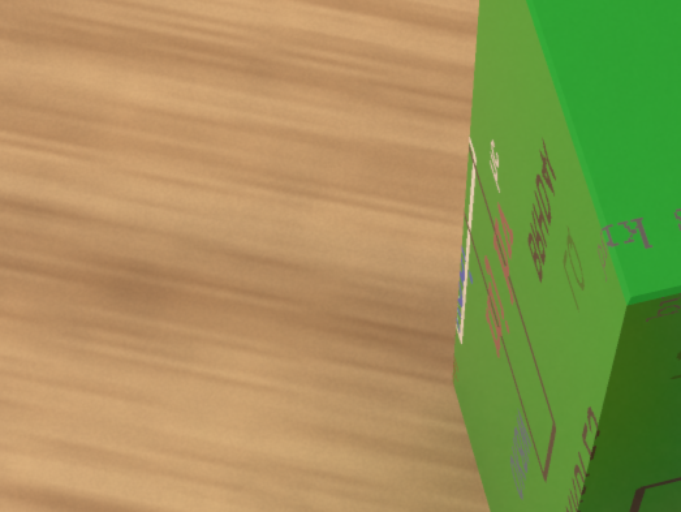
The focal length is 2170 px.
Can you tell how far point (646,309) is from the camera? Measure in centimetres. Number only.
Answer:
31.1
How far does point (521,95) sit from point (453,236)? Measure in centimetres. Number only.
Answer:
18.8
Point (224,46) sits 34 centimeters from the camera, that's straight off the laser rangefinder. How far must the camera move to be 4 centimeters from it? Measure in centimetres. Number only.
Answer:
30
